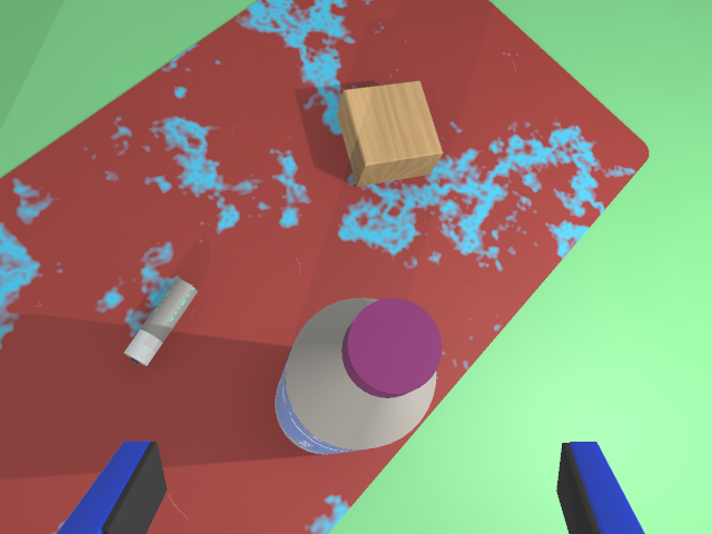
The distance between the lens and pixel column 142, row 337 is 350 mm.
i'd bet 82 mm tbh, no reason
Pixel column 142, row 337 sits 350 mm from the camera.
